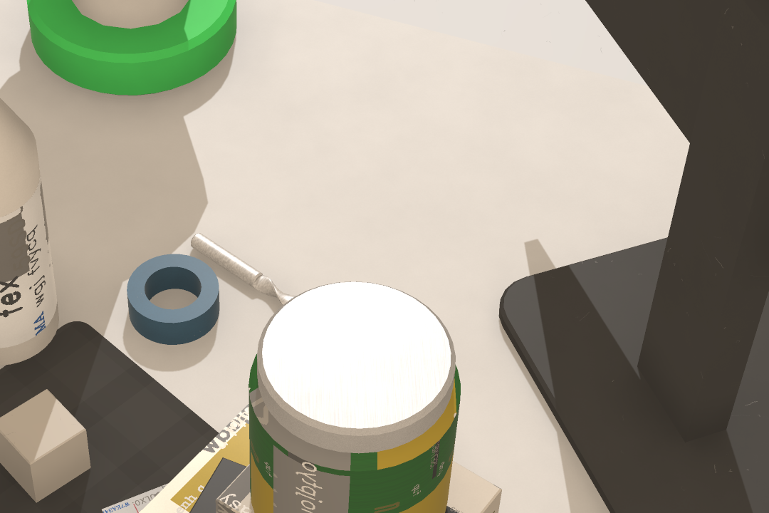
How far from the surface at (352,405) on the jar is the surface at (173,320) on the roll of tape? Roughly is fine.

About 33 cm.

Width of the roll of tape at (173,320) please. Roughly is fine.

About 5 cm.

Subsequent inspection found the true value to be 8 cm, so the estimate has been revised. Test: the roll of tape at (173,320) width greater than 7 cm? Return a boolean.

True

